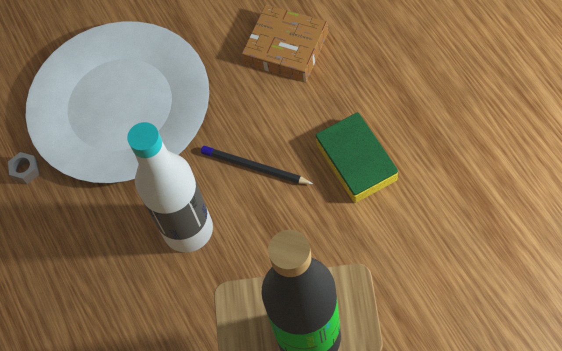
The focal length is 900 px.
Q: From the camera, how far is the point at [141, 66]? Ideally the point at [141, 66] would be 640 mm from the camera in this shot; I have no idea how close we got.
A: About 1159 mm.
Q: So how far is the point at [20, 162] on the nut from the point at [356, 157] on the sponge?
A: About 413 mm.
